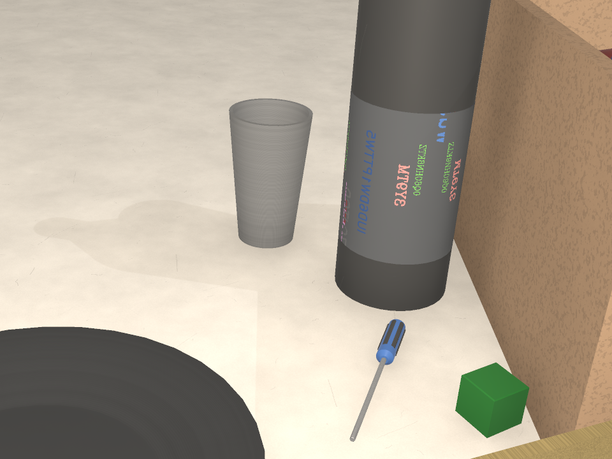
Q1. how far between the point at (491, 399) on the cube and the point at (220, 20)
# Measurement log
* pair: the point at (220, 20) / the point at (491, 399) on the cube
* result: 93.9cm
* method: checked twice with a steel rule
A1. 93.9cm.

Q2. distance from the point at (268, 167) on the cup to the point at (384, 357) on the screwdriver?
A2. About 16.4cm.

